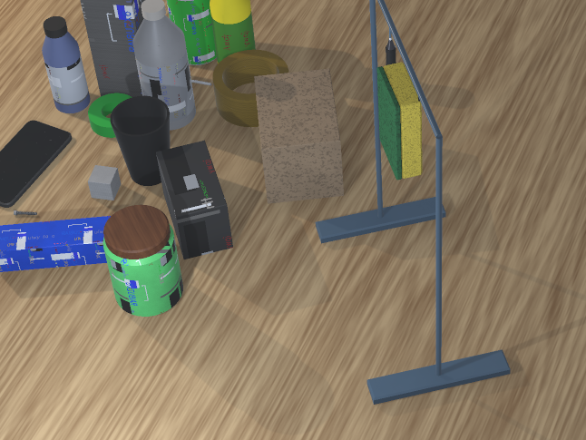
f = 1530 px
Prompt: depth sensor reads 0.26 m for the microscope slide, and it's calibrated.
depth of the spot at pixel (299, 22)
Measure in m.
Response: Roughly 2.19 m

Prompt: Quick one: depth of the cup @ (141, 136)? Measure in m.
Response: Roughly 1.91 m

